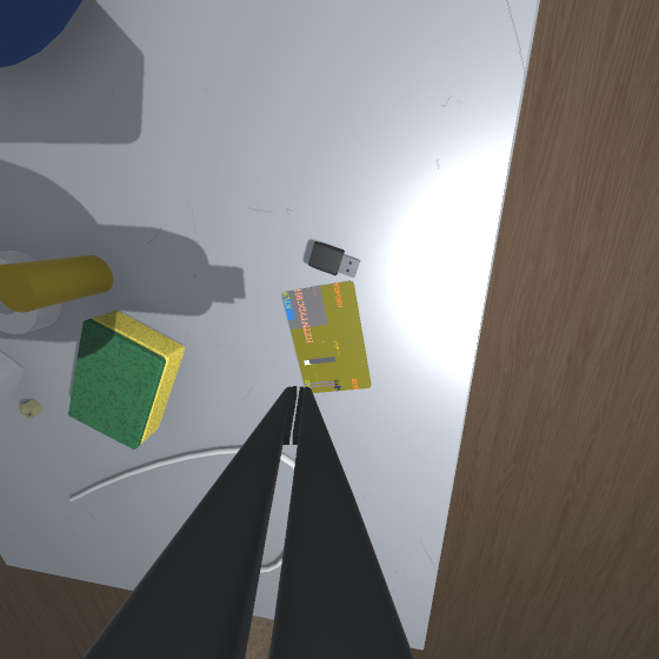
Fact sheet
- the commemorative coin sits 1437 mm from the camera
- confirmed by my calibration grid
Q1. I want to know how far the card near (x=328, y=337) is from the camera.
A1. Approximately 217 mm.

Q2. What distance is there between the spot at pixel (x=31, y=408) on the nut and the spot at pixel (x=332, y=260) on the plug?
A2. Approximately 337 mm.

